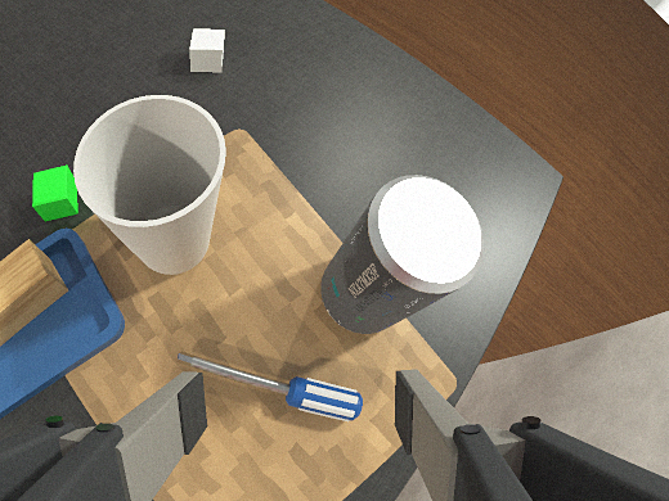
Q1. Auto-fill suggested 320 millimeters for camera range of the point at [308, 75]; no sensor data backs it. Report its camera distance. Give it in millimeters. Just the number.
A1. 386

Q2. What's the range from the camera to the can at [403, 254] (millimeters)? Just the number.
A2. 199

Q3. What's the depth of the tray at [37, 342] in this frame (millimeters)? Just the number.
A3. 243

